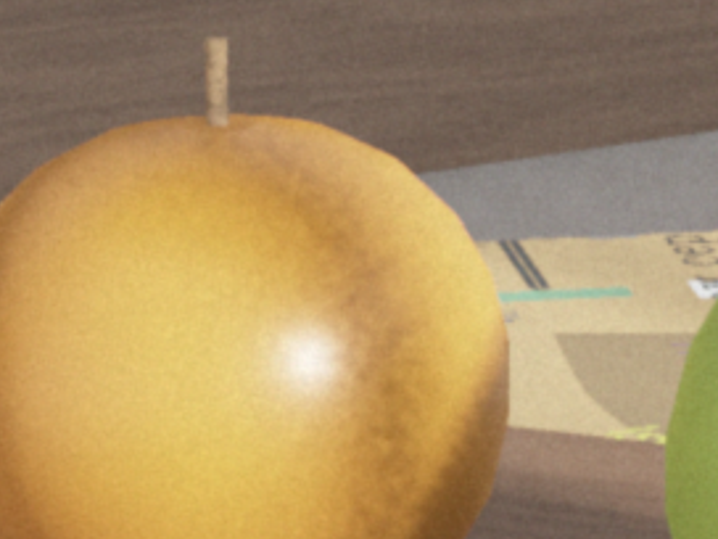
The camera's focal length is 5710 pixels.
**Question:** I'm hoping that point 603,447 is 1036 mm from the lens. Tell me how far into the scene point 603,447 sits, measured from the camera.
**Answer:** Roughly 770 mm.

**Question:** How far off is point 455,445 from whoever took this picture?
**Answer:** Roughly 659 mm.

